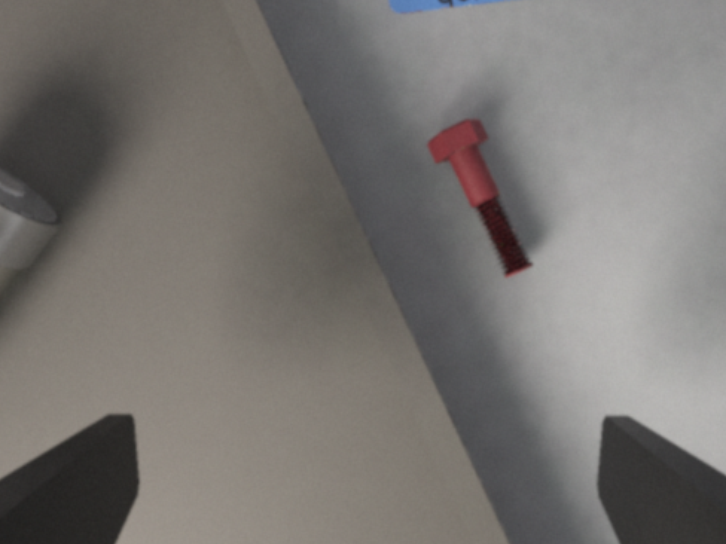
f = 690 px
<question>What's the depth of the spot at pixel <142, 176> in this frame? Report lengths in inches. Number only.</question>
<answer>7.1</answer>
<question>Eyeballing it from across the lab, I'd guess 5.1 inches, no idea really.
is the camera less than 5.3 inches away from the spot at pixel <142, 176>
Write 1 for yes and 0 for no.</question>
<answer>0</answer>
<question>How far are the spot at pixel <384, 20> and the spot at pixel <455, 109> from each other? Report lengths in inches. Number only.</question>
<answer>1.2</answer>
